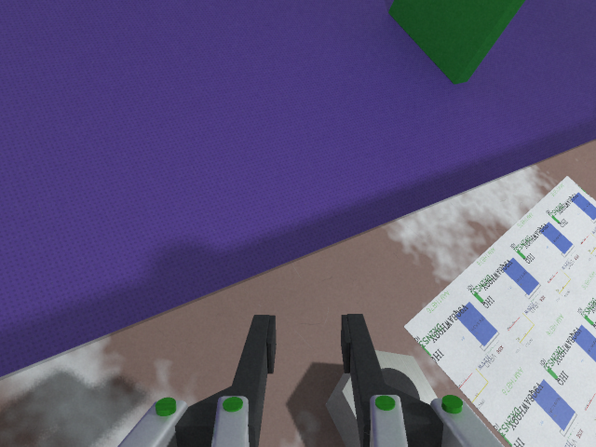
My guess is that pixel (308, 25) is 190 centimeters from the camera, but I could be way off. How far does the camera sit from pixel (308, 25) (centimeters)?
167.4 centimeters

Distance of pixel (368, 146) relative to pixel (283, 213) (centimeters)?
38.9 centimeters

